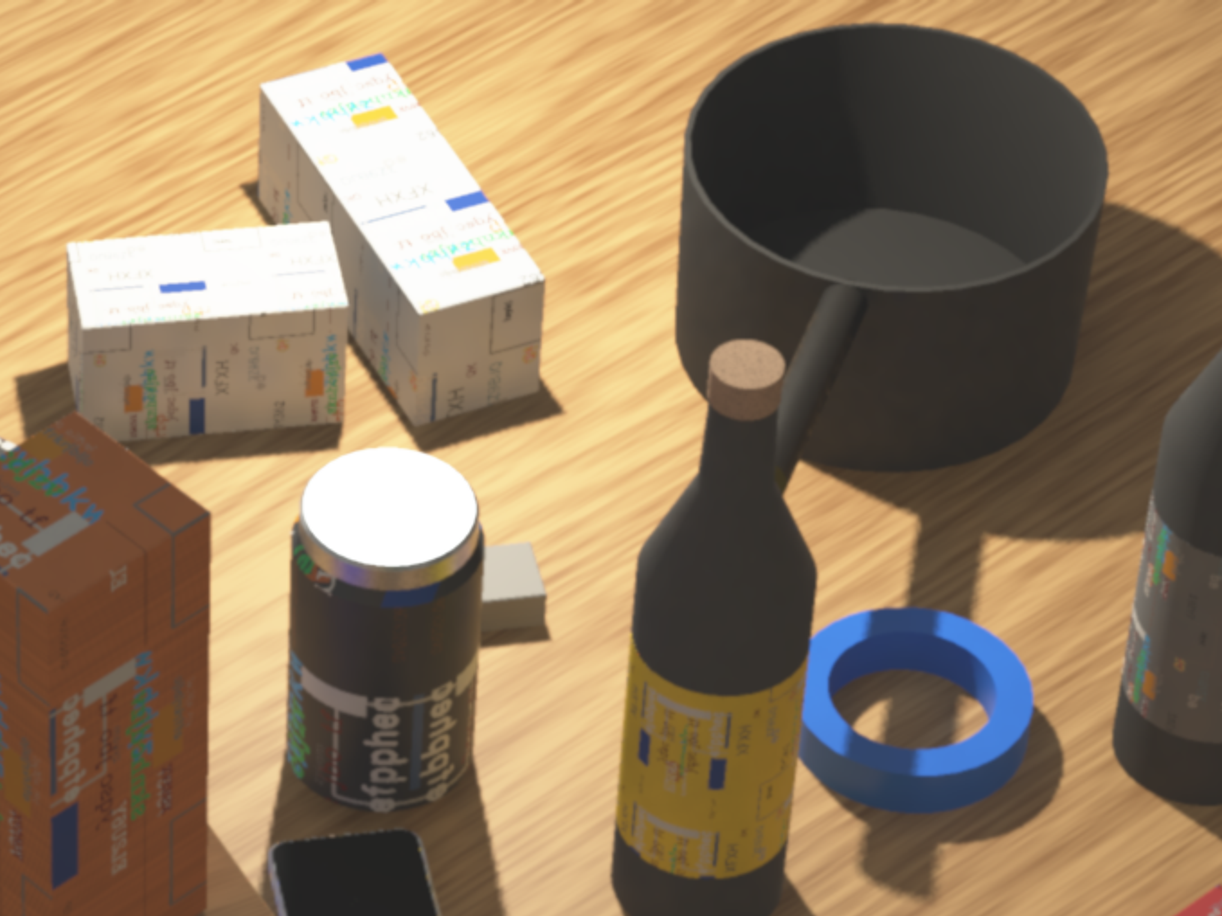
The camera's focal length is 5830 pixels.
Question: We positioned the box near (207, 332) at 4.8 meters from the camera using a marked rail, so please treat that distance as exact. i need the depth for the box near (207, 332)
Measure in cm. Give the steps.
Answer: Depth ≈ 480.0 cm (given)
No estimate is needed, so the answer is 480.0 cm.
